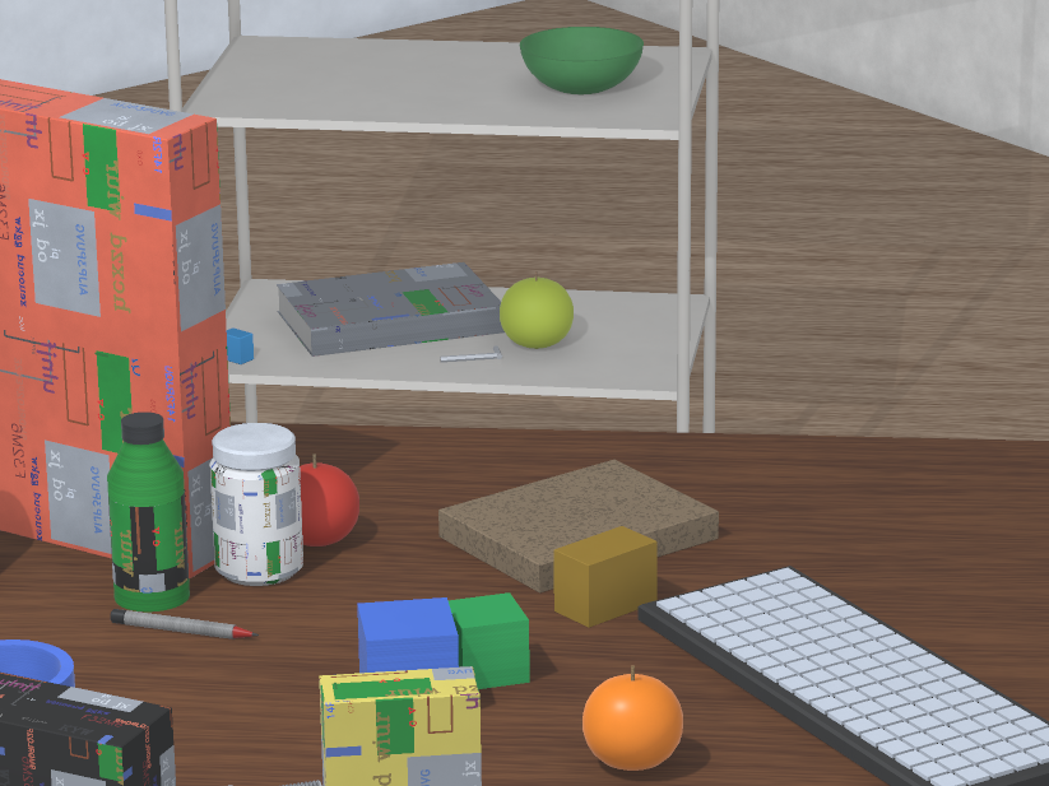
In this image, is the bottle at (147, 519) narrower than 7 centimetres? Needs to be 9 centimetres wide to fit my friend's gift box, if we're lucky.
Yes.
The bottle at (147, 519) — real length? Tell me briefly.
I make the bottle at (147, 519) about 14 centimetres.
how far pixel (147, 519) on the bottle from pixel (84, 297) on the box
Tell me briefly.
Somewhere around 17 centimetres.
